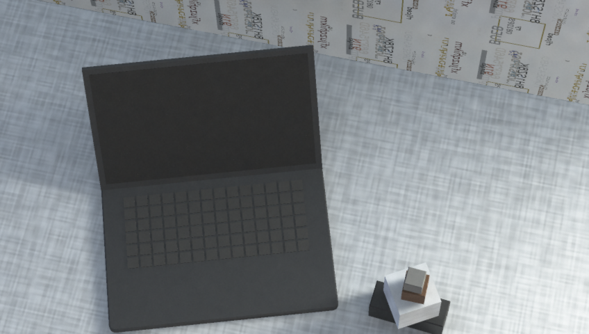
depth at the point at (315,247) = 7.6 ft
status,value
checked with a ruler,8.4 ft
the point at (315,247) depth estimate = 8.4 ft
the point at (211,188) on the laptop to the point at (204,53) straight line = 0.8 ft
